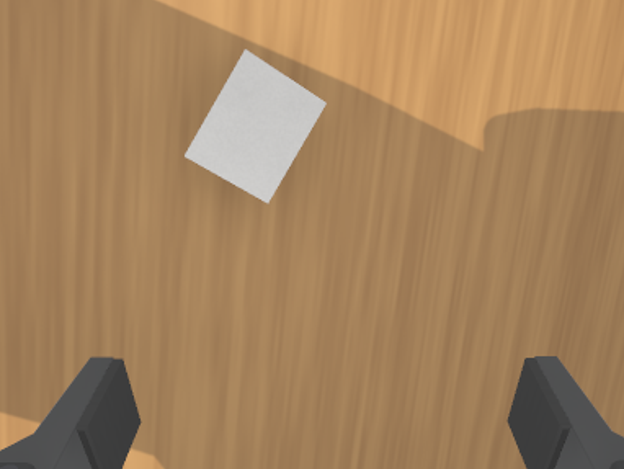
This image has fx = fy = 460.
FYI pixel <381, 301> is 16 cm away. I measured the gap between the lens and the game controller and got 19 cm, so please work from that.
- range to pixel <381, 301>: 16 cm.
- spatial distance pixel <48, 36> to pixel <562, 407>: 16 cm.
